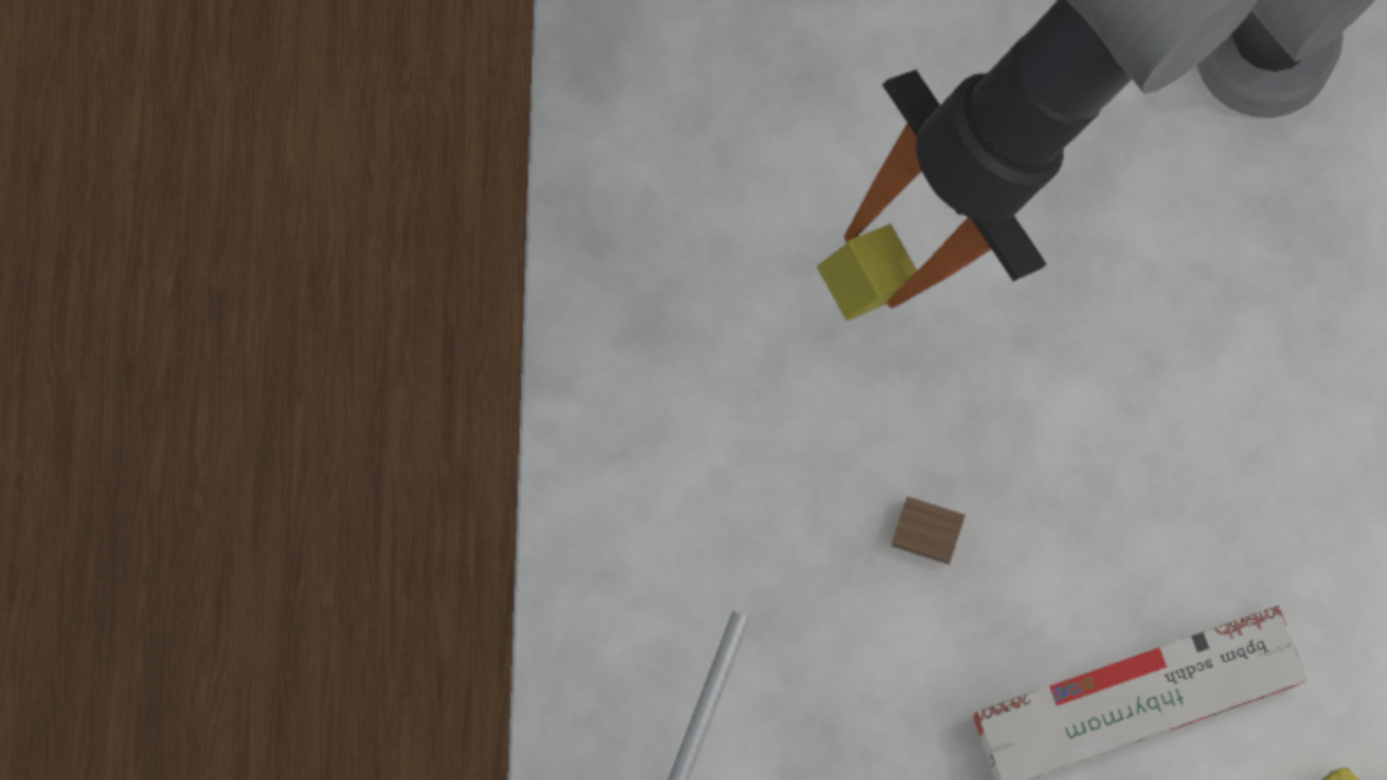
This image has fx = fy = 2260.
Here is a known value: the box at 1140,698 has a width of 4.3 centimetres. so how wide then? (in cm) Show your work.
Physical size ≈ 4.3 cm (given)
No estimate is needed, so the answer is 4.3 cm.
